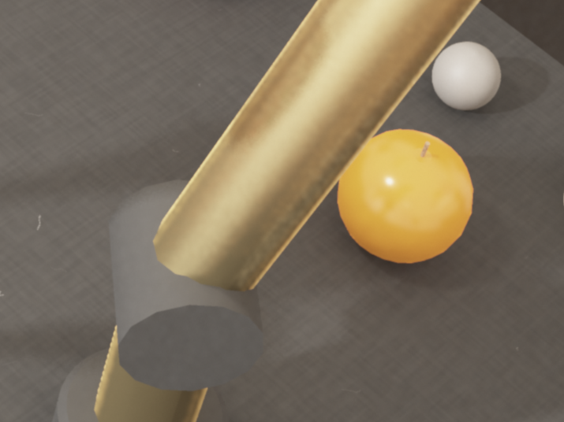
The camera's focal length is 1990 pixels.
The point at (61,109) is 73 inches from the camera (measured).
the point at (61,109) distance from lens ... 73 inches
